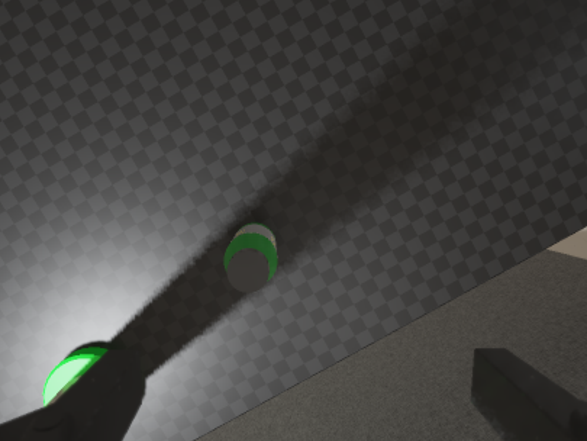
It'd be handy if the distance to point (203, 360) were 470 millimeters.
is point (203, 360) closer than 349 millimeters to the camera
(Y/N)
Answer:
N
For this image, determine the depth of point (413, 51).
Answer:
Looks like 406 millimeters.
